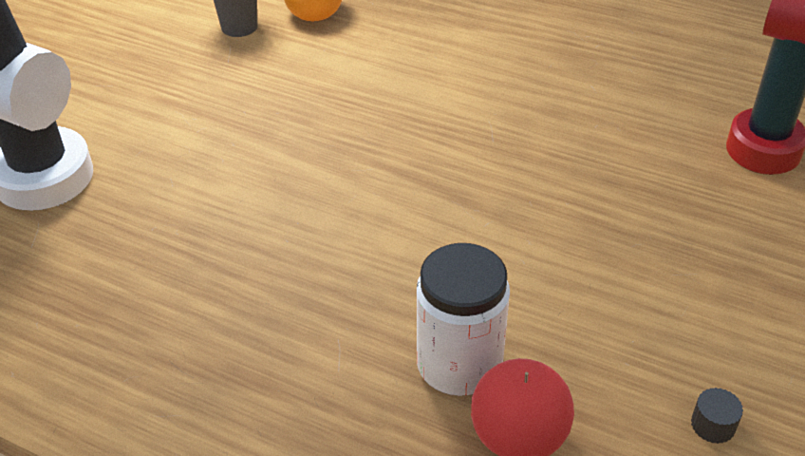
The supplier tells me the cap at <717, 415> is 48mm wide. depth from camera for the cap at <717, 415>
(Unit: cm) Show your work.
Real span = 4.8 cm (as stated)
Edges: (695, 408), (738, 422)
Span in the image = √((738 - 695)² + (422 - 408)²) = 45 px
Focal length ≈ 980 px
Depth = focal length · real span / span in the image = 980 · 4.8 / 45 = 104.5 cm
